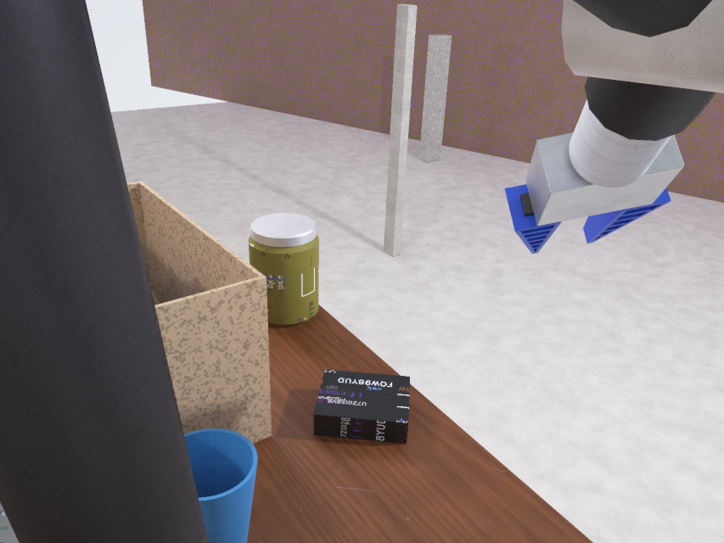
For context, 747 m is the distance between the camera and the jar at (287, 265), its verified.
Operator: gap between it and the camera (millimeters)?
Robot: I think there's been a mix-up: it looks like 747 mm, not 747 m.
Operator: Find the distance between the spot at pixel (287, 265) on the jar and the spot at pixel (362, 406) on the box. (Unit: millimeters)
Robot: That's roughly 212 mm.
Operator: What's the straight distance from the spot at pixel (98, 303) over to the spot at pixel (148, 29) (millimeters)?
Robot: That's roughly 6111 mm.
